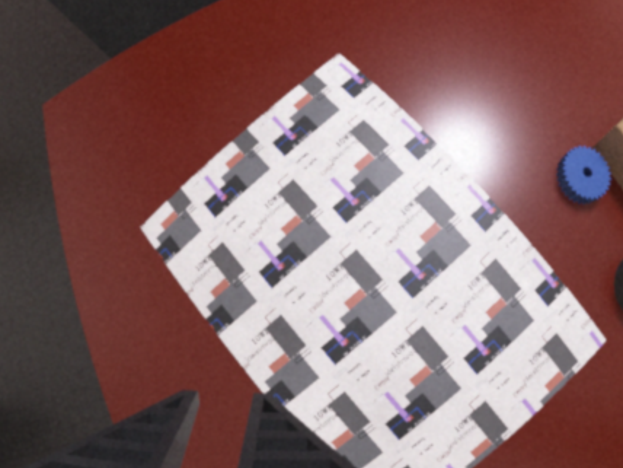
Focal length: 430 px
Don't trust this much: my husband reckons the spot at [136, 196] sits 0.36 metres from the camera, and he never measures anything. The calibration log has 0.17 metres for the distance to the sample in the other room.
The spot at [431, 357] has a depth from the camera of 0.27 metres.
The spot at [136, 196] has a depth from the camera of 0.33 metres.
